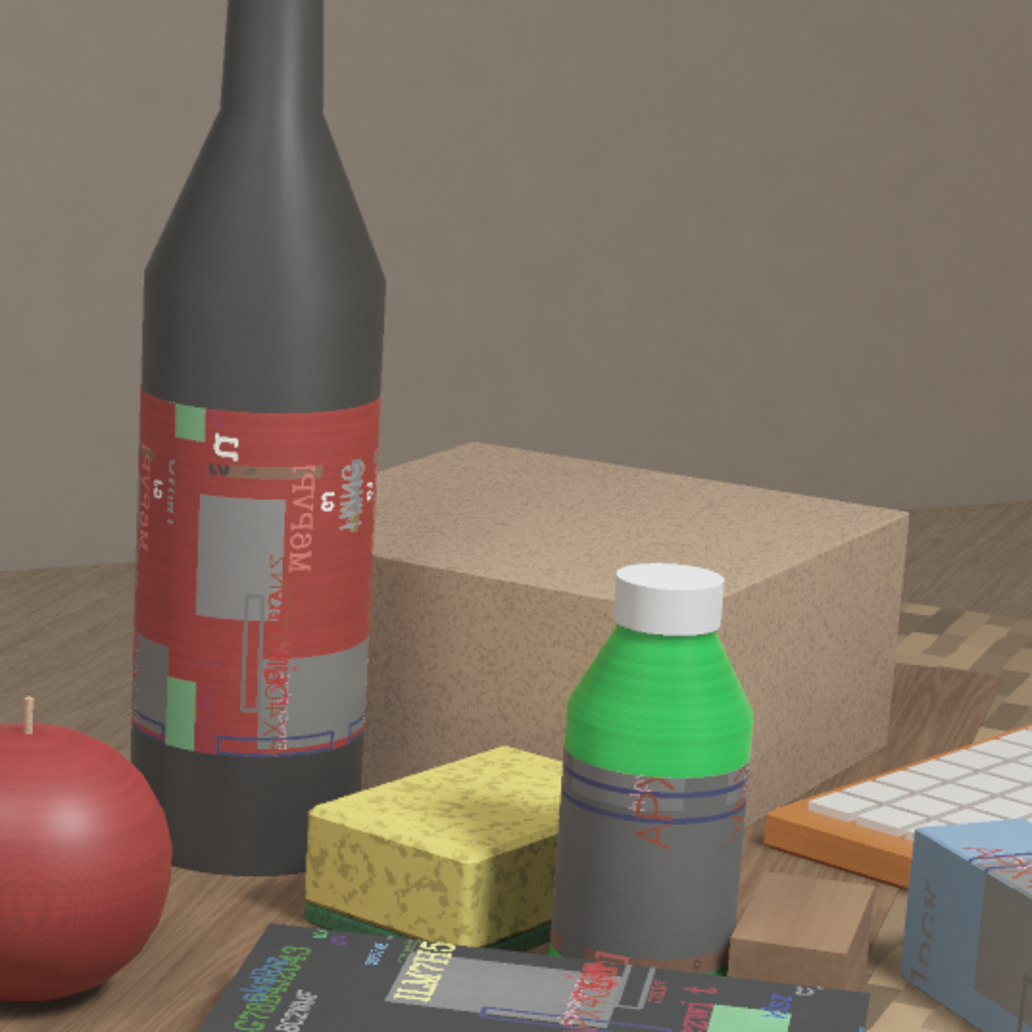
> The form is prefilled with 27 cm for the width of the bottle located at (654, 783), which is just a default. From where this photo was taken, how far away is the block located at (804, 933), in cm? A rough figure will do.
94
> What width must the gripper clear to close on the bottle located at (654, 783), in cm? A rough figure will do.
5
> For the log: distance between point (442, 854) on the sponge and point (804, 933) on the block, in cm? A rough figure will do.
11
